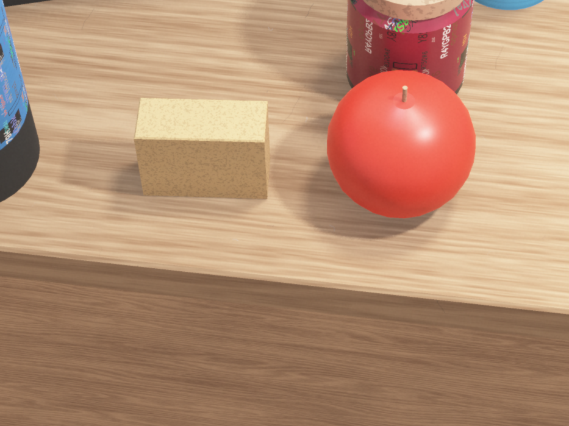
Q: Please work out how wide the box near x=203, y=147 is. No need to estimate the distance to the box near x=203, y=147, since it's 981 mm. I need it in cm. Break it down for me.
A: Depth = 98.1 cm, as given
Endpoints: (134, 146), (269, 150)
Size in the image = √((269 - 134)² + (150 - 146)²) = 135 px
Focal length ≈ 1410 px
Real size = depth · size in the image / focal length = 98.1 · 135 / 1410 = 9.4 cm
